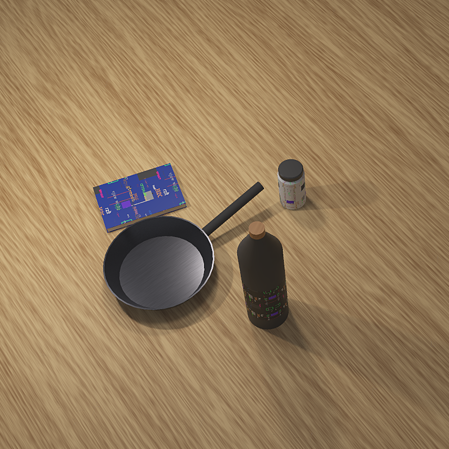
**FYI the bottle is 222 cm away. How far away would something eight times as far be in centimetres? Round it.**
1776 cm

